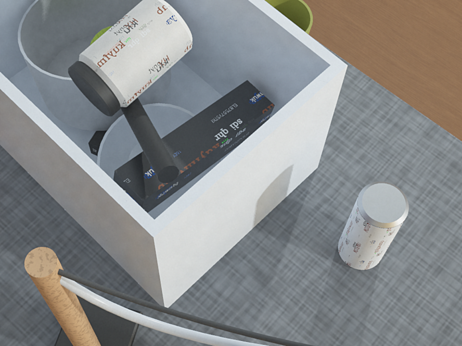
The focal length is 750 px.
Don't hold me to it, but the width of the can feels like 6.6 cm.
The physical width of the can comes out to 5.2 cm.
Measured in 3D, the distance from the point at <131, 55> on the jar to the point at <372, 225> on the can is 29.7 cm.
